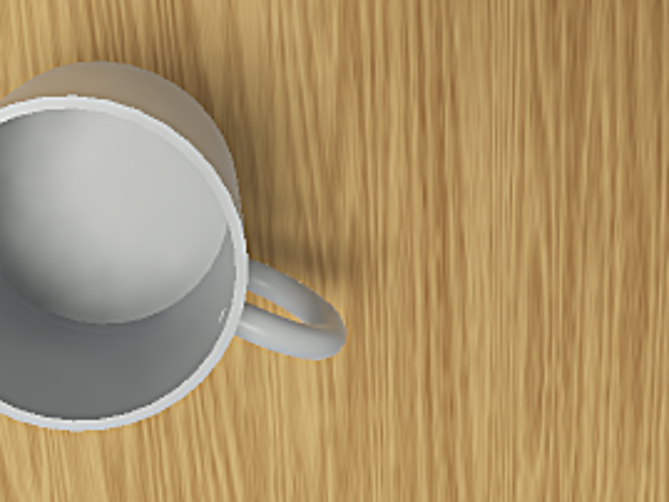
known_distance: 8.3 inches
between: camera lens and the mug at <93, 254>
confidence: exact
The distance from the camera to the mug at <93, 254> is 8.3 inches.
